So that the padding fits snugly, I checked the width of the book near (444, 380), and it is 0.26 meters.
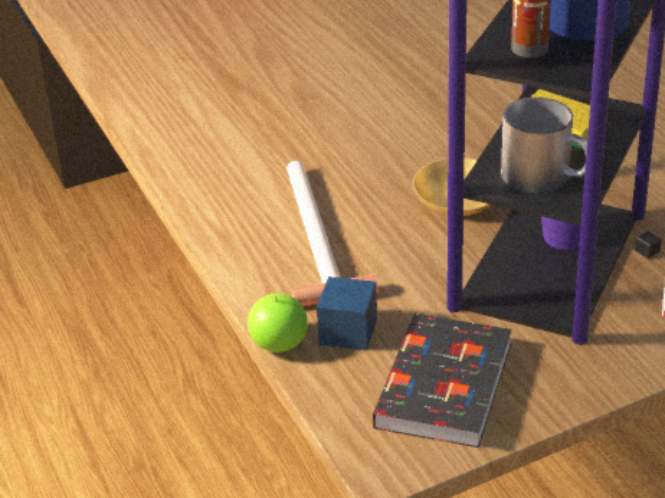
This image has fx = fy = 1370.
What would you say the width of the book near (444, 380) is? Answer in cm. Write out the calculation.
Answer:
Physical span: about 26.0 cm (given)
No estimate is needed, so the answer is 26.0 cm.
